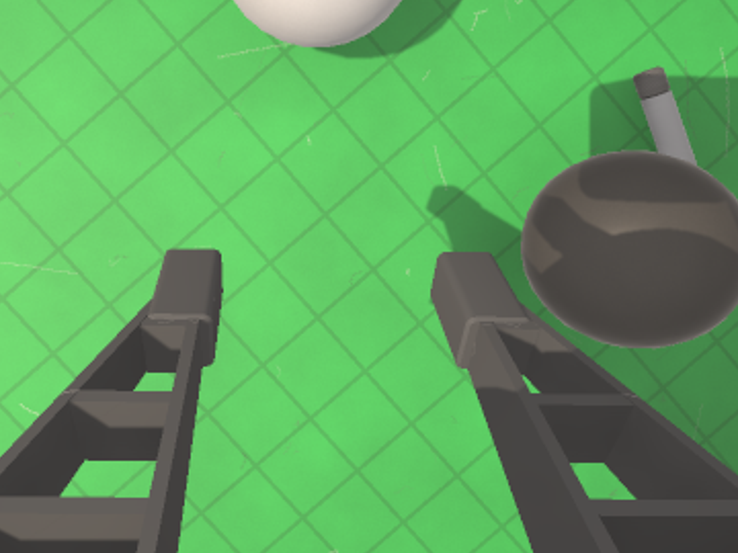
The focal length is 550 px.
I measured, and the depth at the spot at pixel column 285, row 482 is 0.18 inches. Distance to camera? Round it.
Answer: 0.18 inches can't be right. It looks like about 9 inches.
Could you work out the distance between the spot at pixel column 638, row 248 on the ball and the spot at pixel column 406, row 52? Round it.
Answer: 4 inches
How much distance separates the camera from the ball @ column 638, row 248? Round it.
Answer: 7 inches
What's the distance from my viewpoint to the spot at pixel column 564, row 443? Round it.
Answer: 3 inches
